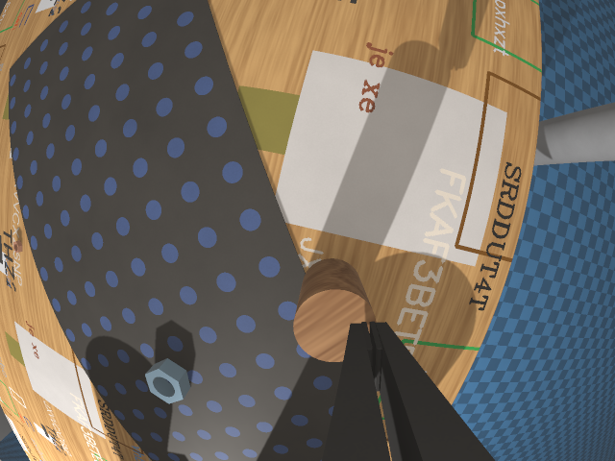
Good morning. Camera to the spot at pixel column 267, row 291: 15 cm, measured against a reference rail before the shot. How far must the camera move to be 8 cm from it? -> 7 cm.
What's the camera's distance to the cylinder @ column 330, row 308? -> 10.1 cm.
